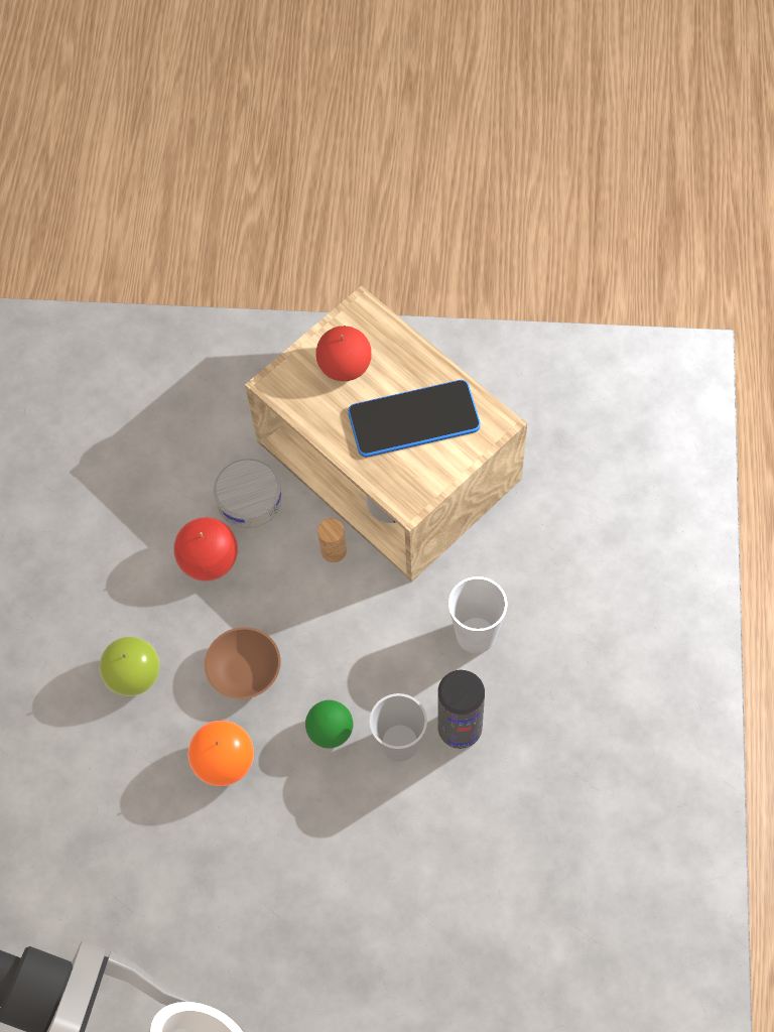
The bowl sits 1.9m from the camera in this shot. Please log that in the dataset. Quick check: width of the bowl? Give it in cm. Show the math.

Depth = 190.0 cm (from the question)
Endpoints: (205, 663), (279, 663)
Apparent size = 279 − 205 = 74 px
Focal length ≈ 1620 px
Physical size = depth × apparent size / focal length = 190.0 × 74 / 1620 = 8.7 cm
